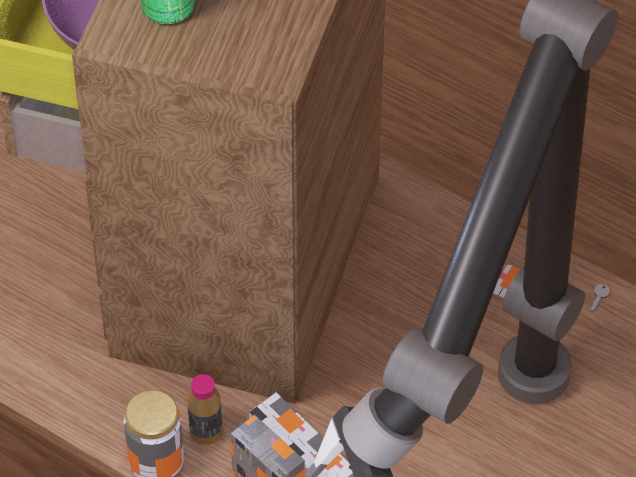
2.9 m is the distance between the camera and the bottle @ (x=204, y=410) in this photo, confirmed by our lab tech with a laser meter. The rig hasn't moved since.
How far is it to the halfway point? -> 1.45 m
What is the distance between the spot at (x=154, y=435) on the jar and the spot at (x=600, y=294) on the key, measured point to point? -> 0.66 m
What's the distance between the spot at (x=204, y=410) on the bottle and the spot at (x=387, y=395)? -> 0.54 m
